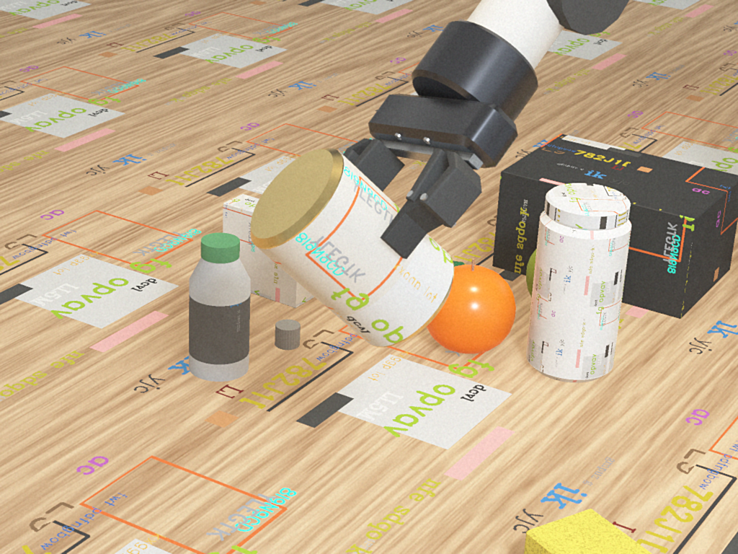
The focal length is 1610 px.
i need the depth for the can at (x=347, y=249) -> 93cm.
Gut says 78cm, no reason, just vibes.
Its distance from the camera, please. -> 93cm.
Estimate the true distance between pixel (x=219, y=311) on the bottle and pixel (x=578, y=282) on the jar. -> 28cm.
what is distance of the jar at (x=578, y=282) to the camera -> 125cm.
